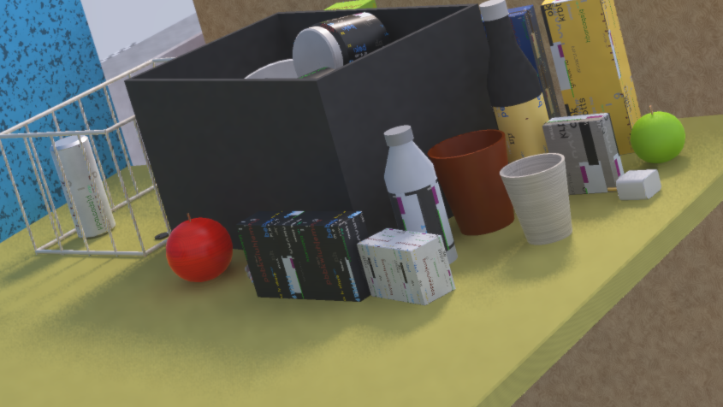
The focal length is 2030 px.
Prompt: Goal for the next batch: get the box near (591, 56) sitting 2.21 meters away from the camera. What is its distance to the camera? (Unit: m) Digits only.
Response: 2.4

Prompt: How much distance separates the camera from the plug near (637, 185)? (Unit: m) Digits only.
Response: 2.24

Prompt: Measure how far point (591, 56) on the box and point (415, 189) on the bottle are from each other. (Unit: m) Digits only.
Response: 0.33

